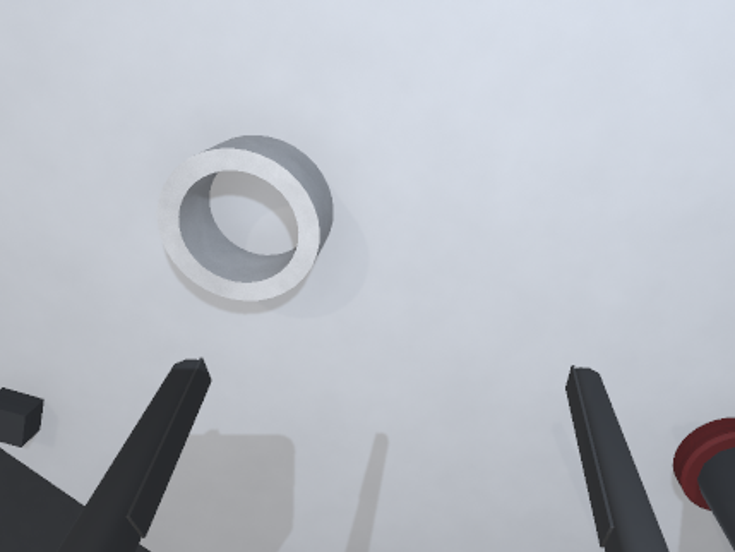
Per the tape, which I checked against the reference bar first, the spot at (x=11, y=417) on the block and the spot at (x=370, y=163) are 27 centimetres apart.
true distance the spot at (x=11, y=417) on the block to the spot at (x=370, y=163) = 27 centimetres.
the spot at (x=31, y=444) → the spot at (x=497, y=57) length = 38.2 centimetres.
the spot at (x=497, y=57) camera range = 24.2 centimetres.
